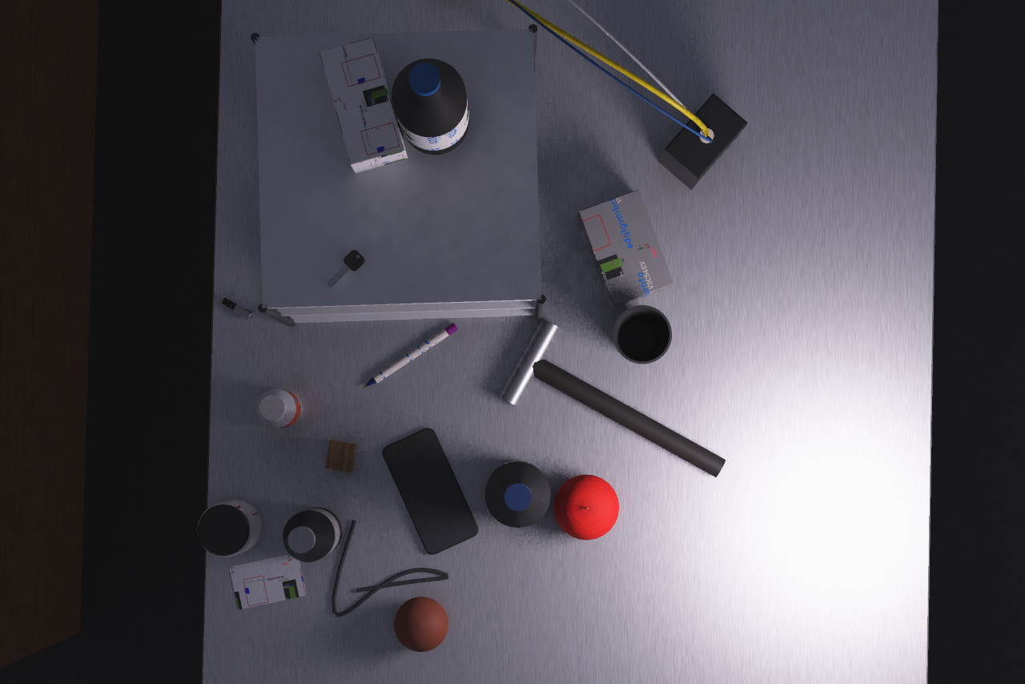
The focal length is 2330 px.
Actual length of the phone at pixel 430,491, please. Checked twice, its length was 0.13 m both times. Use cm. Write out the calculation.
Actual size = 13.0 cm (from the question)
Answer: 13.0 cm
